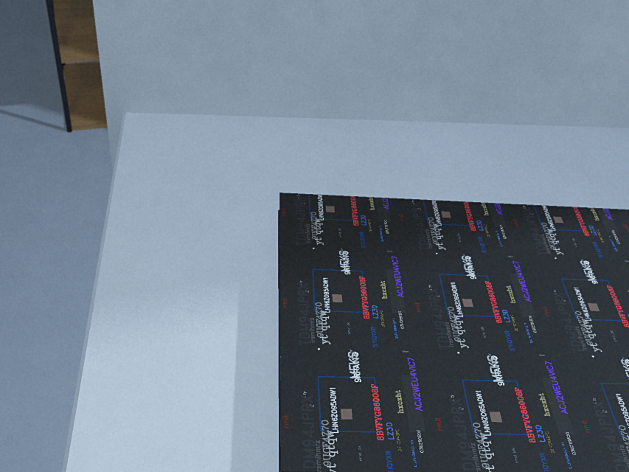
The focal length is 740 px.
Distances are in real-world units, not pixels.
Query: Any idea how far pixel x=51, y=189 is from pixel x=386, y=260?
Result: 119.8 centimetres
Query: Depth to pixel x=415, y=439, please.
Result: 29.1 centimetres
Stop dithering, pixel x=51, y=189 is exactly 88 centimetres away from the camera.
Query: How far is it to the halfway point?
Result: 44 centimetres
